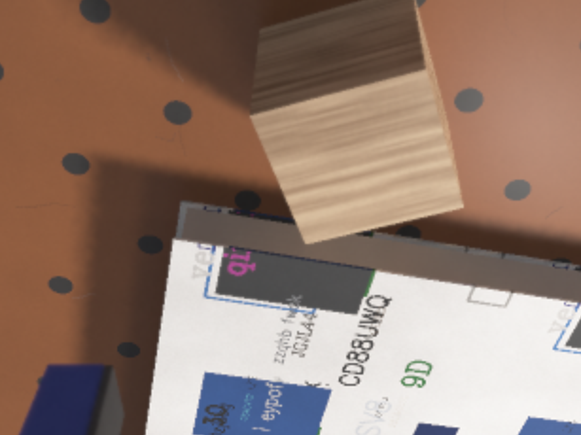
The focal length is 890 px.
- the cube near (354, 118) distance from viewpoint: 194 millimetres
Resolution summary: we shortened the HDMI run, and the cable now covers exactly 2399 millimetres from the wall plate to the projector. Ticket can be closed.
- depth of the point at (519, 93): 234 millimetres
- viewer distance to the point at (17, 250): 276 millimetres
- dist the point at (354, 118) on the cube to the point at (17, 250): 132 millimetres
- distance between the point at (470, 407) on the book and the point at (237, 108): 129 millimetres
